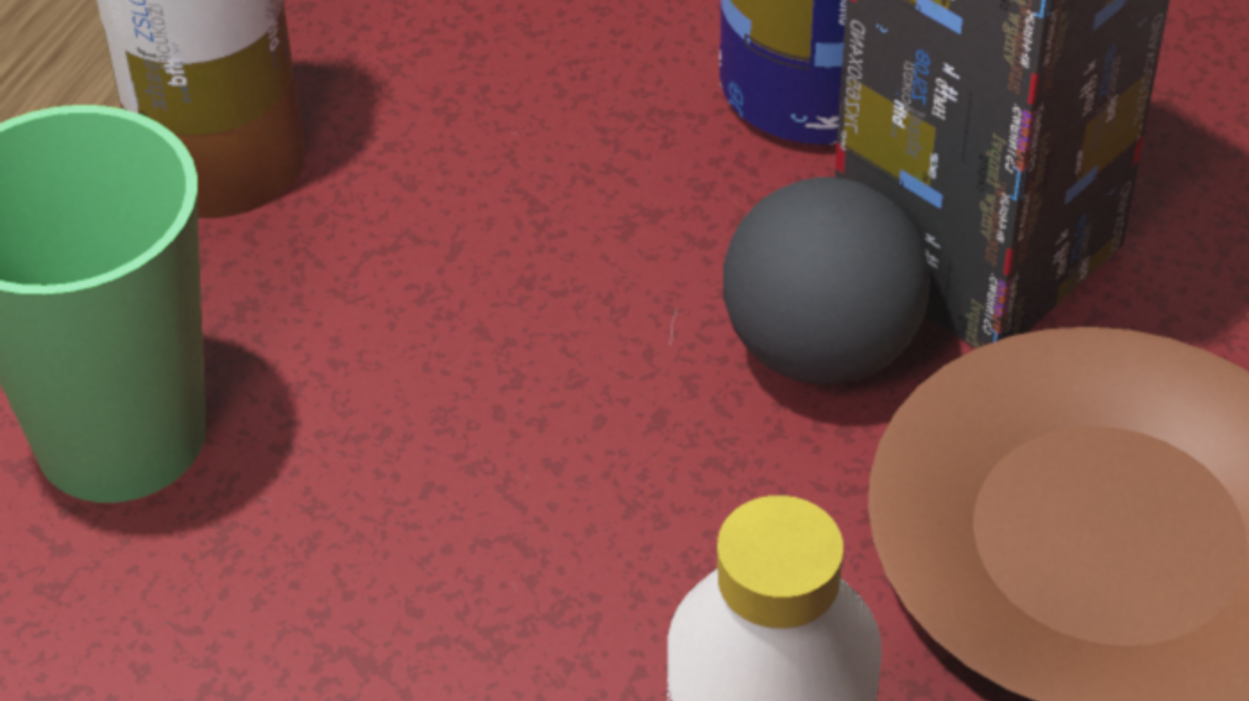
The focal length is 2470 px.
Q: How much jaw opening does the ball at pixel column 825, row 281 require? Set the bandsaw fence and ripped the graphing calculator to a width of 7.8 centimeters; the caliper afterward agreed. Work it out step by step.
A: Depth ≈ 77.6 cm
Endpoints: (723, 280), (929, 280)
Span in pixels = 929 − 723 = 206 px
Physical span = depth × span in pixels / focal length = 77.6 × 206 / 2470 = 6.5 cm
